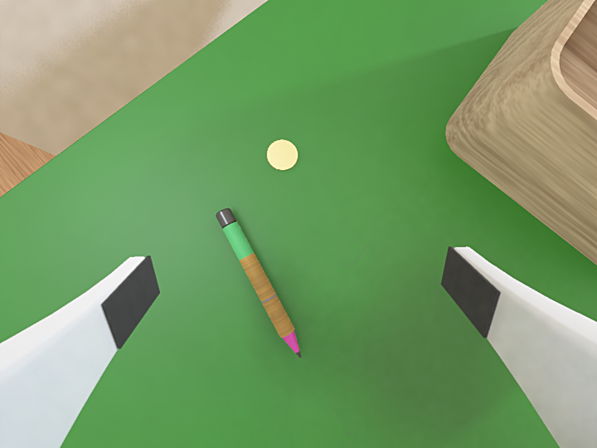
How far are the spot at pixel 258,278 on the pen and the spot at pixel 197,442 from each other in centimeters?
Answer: 11
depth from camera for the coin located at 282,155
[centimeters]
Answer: 19.9
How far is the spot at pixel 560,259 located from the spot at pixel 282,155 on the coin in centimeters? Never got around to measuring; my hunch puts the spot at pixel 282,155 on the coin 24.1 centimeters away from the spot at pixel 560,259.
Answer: 21.9
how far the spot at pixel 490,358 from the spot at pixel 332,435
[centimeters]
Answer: 12.2
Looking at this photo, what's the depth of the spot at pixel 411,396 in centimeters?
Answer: 19.5
